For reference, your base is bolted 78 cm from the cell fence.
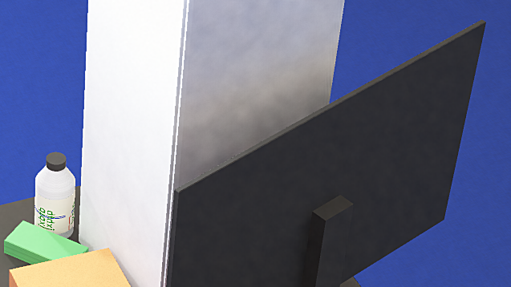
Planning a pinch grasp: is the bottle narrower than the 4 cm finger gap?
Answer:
No
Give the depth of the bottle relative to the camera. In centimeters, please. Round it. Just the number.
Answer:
293
